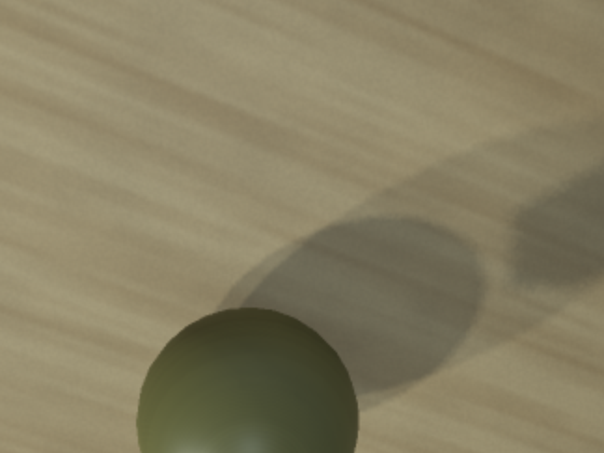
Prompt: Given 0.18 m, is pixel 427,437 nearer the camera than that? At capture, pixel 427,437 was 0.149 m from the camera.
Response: yes

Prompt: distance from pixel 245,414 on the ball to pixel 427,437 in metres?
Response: about 0.052 m

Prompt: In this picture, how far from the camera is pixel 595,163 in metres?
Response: about 0.137 m

